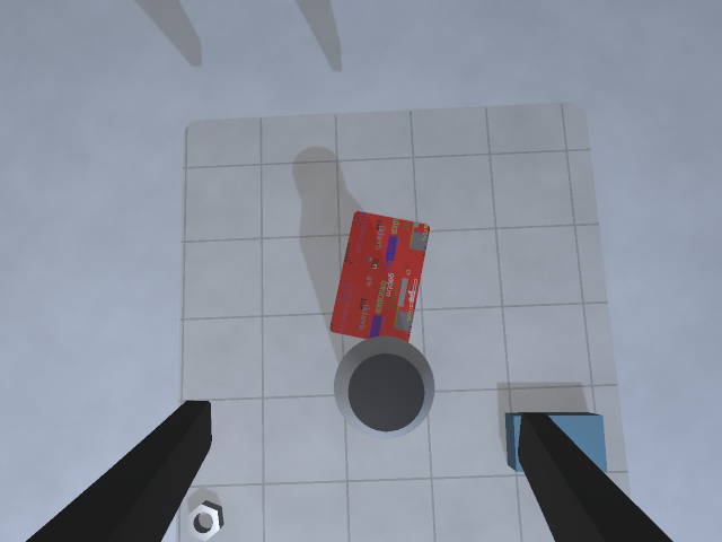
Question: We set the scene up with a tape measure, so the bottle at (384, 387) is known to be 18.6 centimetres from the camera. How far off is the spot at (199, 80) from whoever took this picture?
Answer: 35.1 centimetres

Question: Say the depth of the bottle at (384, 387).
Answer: 18.6 centimetres

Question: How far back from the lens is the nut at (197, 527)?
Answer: 29.9 centimetres

